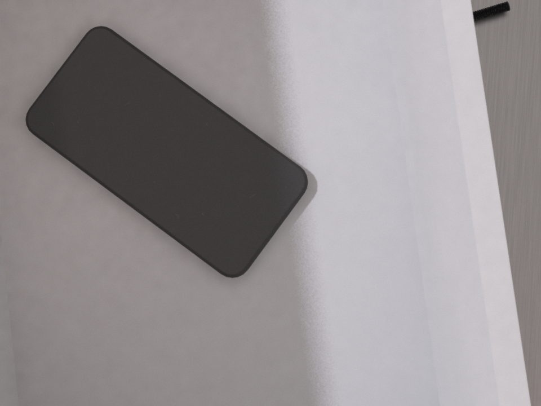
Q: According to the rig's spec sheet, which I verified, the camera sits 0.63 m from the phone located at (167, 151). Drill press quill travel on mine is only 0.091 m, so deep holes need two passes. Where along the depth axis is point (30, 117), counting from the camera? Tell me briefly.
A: It's 0.635 m away.
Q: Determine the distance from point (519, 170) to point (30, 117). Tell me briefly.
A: It comes to 0.284 m.
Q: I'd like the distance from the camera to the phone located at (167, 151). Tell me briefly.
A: It's 0.63 m away.
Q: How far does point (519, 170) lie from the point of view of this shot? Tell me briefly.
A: The camera is 0.632 m from point (519, 170).
